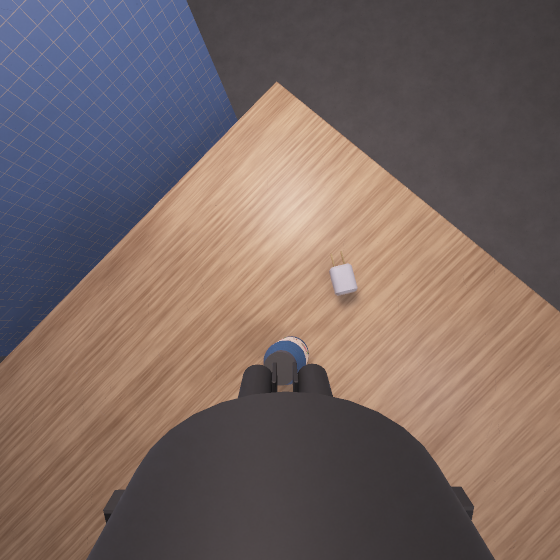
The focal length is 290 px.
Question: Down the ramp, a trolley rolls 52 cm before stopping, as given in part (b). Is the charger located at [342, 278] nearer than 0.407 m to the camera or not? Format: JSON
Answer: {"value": true}

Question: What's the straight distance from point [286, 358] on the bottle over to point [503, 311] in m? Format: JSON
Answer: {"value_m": 0.269}

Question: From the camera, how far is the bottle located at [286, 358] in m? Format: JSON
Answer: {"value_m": 0.261}

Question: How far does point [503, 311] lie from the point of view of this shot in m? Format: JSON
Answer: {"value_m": 0.336}

